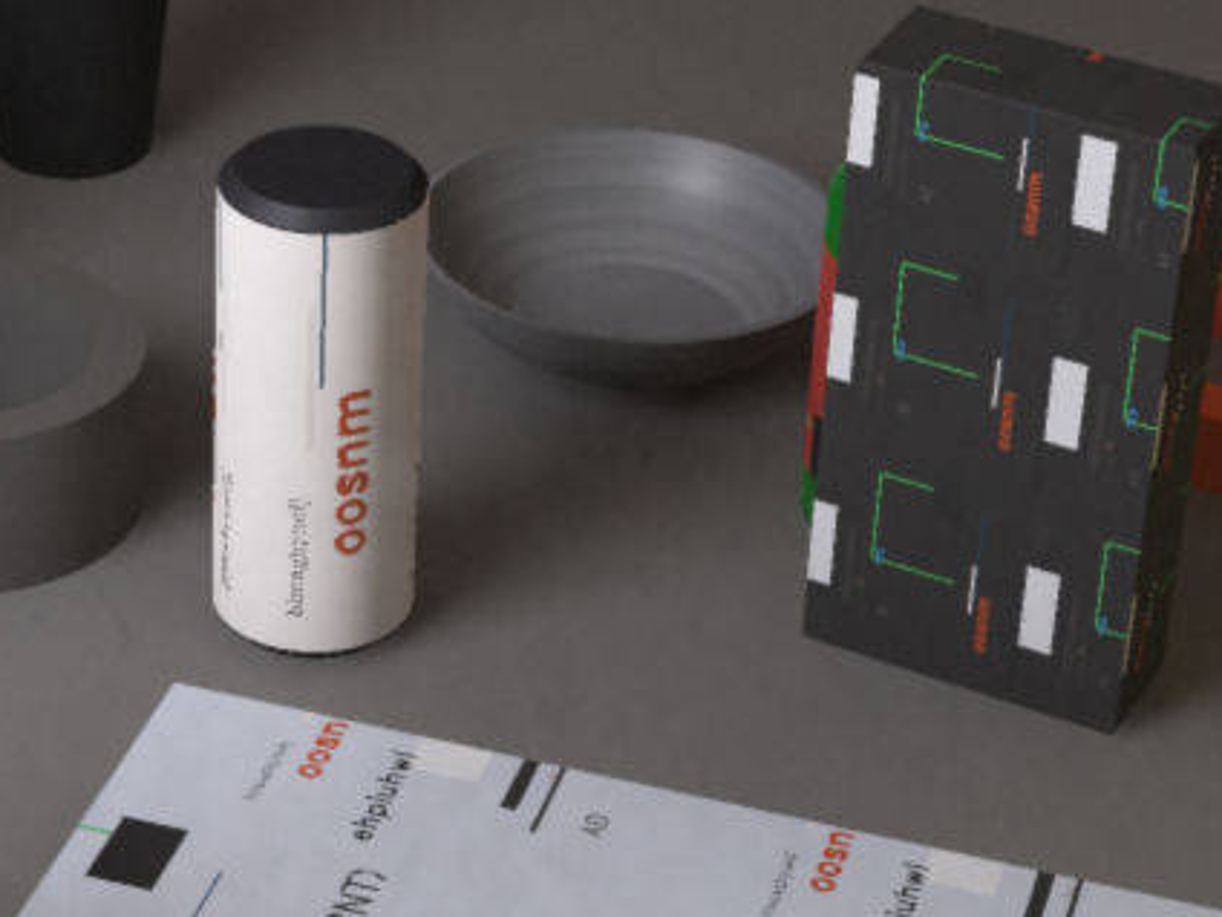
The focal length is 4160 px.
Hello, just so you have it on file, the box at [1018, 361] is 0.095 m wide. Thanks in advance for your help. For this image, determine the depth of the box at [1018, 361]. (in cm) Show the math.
Real size = 9.5 cm (from the question)
Edge pixels: (830, 343), (1201, 398)
Size in pixels = sqrt((1201 - 830)**2 + (398 - 343)**2) = 375 px
Distance = focal length * real size / size in pixels = 4160 * 9.5 / 375 = 105.4 cm
